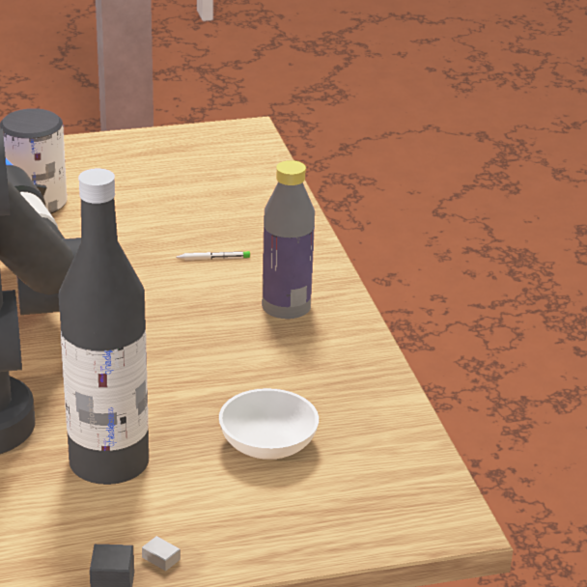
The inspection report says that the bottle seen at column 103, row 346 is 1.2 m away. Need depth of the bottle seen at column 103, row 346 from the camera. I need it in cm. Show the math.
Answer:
Distance from the camera: about 120.0 cm (as stated)
Answer: 120.0 cm
